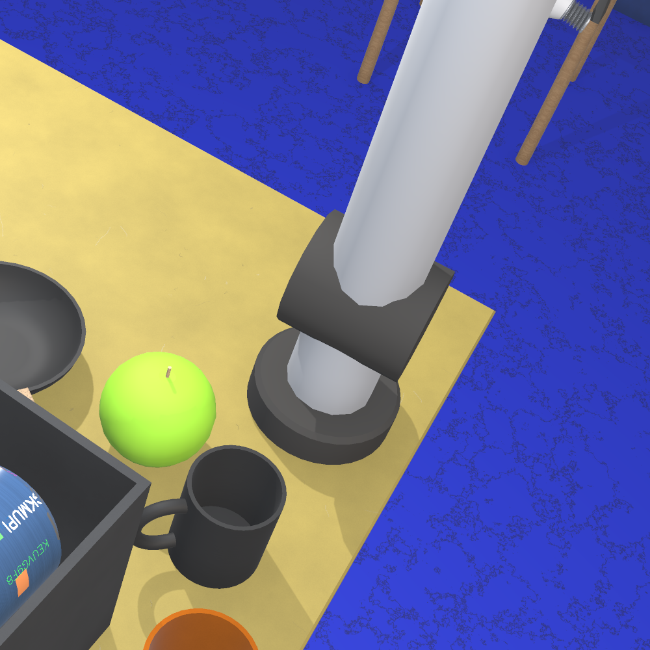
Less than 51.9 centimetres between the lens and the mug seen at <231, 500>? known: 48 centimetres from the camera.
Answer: Yep.
